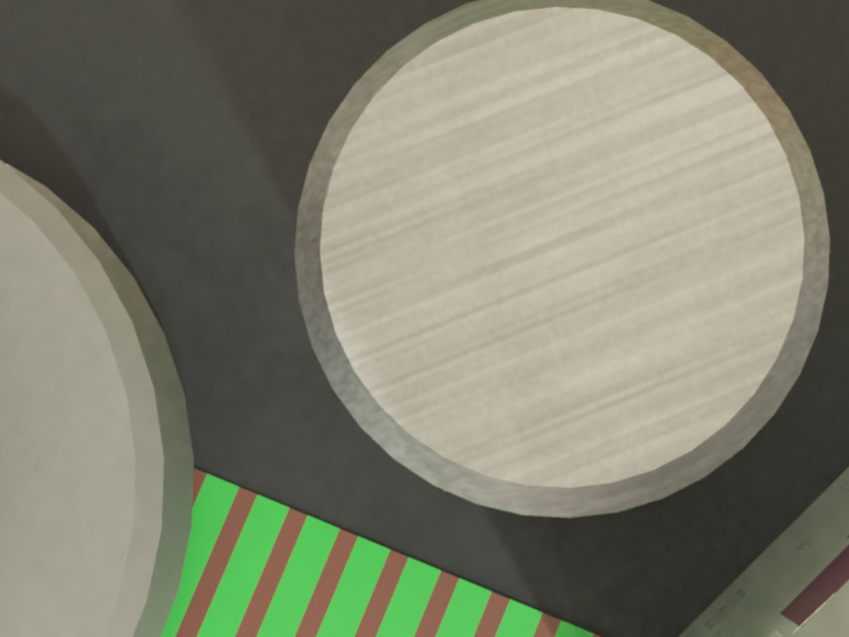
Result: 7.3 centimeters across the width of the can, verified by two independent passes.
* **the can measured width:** 7.3 centimeters
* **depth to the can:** 26.8 centimeters
